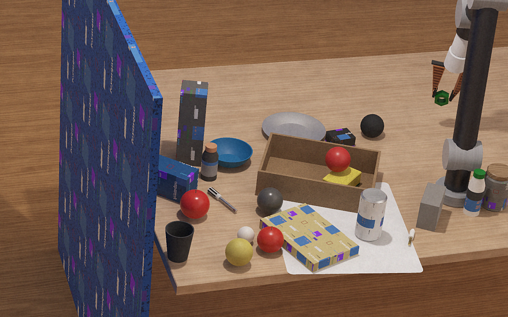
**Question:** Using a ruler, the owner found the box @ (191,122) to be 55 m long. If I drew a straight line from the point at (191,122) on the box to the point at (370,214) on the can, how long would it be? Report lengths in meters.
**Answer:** approx. 0.54 m

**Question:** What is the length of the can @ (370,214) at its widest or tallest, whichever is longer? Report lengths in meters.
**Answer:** approx. 0.13 m

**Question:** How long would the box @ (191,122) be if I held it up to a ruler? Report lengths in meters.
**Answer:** That 55 m doesn't fit this picture. I'd estimate 0.23 m.

